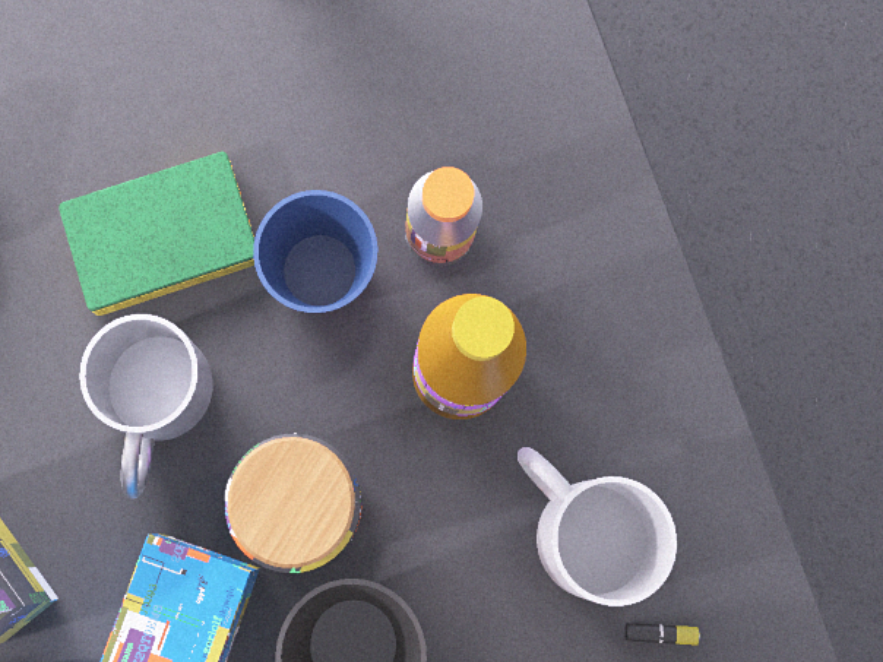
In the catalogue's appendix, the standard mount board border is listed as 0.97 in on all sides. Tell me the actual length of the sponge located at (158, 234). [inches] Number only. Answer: 4.3
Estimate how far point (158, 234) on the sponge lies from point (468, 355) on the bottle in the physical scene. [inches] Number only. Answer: 11.1
